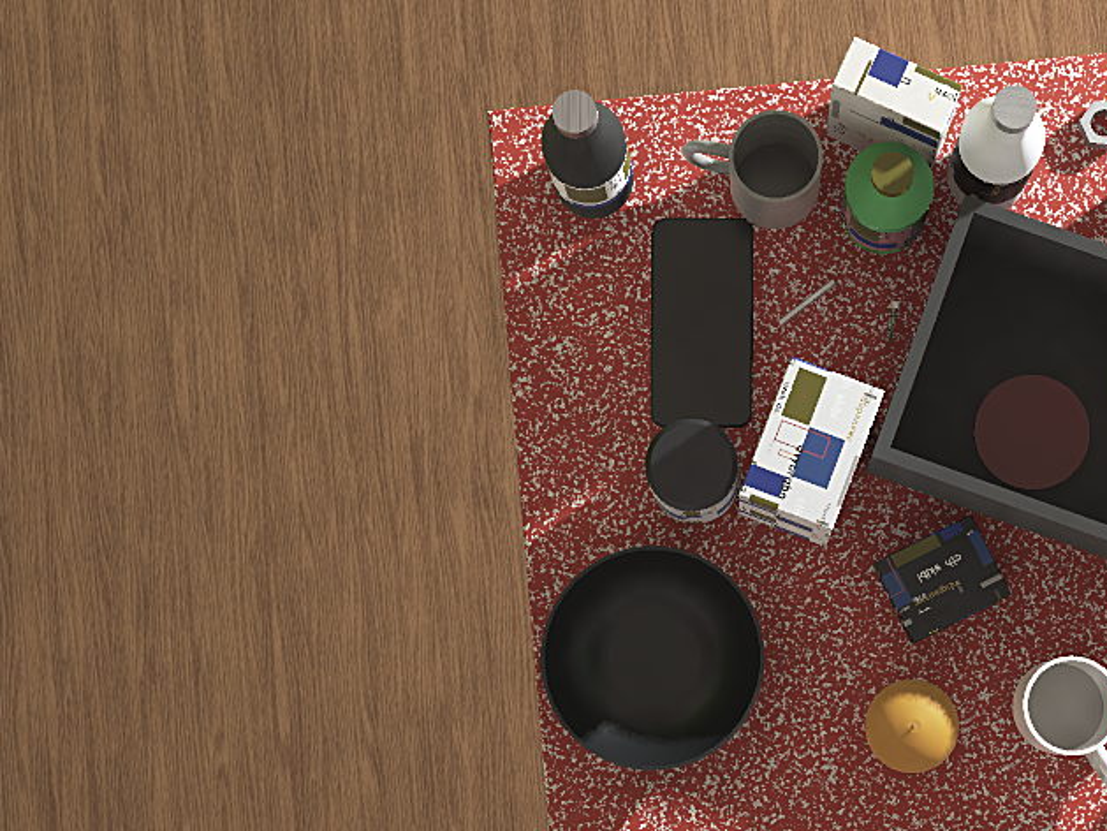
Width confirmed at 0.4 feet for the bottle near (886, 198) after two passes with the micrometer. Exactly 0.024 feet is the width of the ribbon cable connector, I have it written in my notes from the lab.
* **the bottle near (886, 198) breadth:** 0.4 feet.
